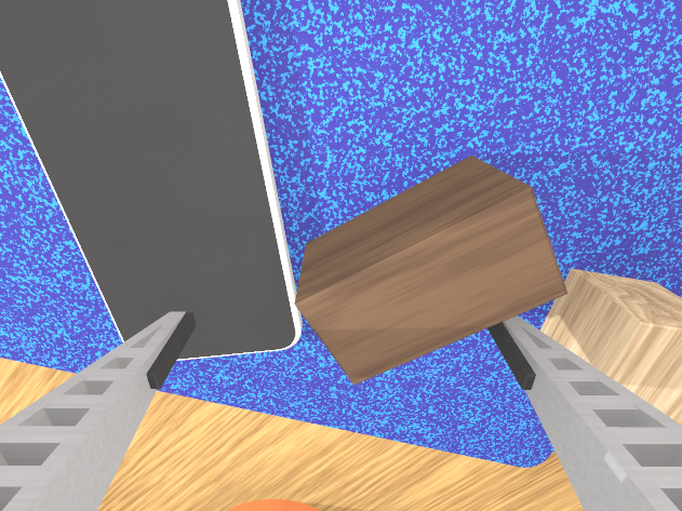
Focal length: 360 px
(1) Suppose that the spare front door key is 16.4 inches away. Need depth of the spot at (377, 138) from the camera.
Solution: ~4.6 inches
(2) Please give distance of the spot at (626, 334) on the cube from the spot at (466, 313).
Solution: ~2.2 inches
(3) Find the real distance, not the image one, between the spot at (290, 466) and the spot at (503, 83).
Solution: ~7.7 inches
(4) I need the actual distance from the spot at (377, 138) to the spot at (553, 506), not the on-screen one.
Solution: ~9 inches
